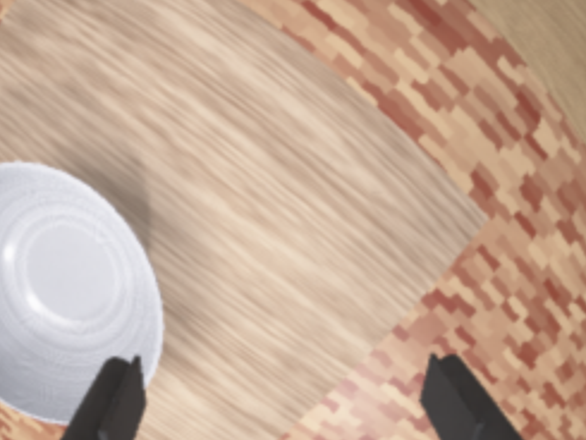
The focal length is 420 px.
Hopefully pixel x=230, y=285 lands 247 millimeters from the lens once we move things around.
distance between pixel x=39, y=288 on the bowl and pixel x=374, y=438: 316 millimeters
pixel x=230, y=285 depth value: 298 millimeters
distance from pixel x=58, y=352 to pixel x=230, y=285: 151 millimeters
